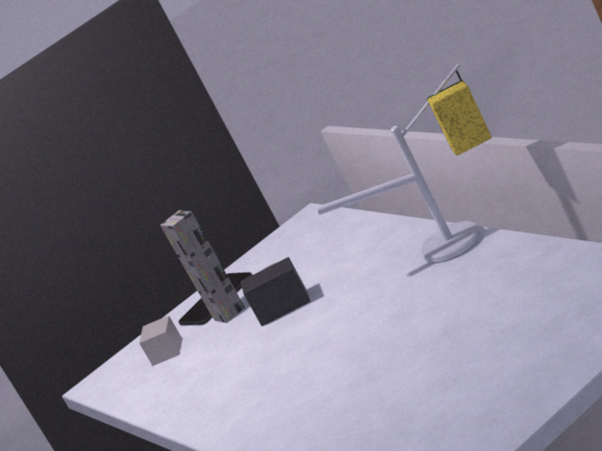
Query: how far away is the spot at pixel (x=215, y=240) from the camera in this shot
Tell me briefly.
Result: It's about 11.1 feet away.
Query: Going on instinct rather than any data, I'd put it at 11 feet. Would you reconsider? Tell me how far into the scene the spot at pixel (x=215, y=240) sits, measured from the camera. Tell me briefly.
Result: 11.1 feet from the camera.
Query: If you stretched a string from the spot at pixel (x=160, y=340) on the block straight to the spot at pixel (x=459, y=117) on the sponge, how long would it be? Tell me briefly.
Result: I'd say 2.1 feet.
